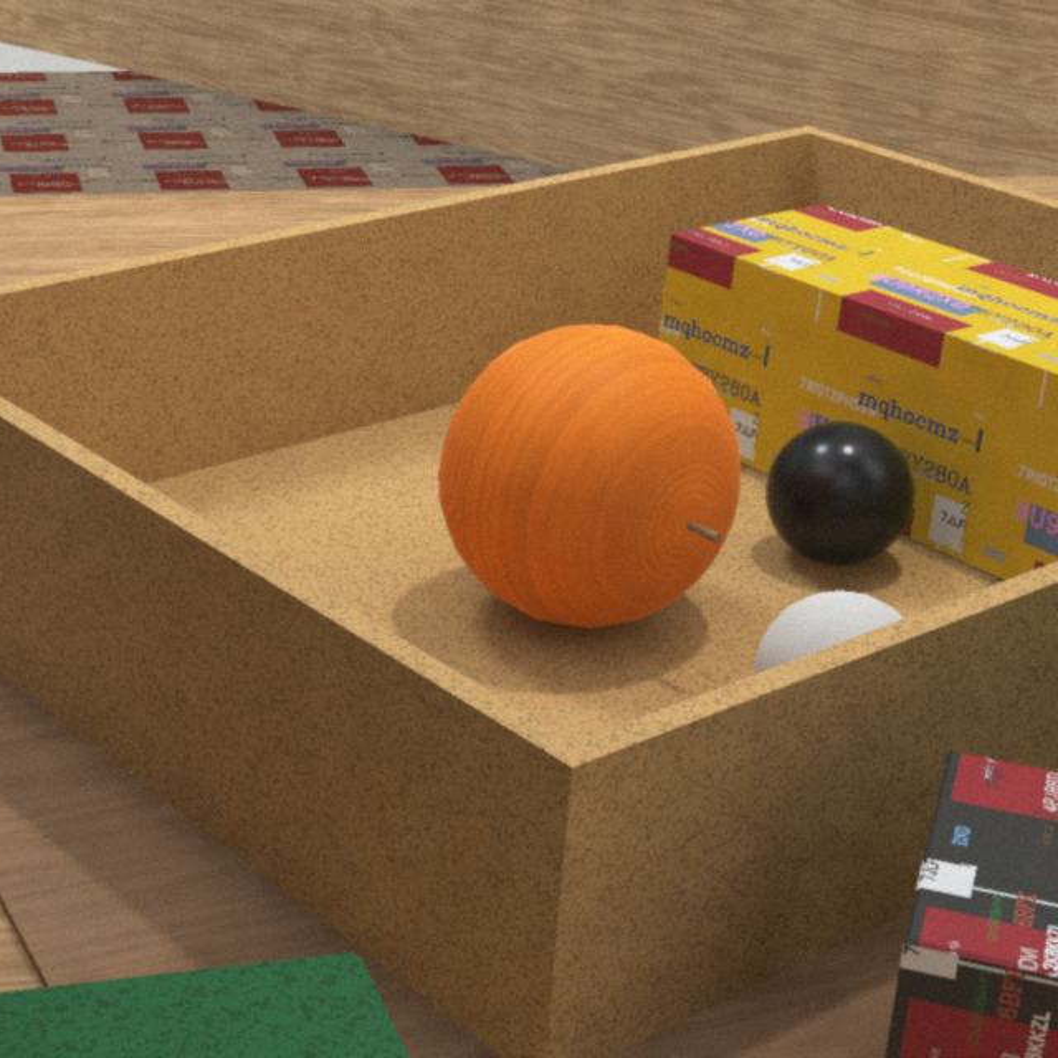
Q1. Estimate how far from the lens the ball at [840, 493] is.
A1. 688 mm.

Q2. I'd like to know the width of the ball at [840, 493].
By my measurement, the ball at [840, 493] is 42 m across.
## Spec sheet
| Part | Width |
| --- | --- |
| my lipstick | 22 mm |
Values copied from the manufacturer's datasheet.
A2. It looks closer to 42 mm, so I'd double-check that 42 m.

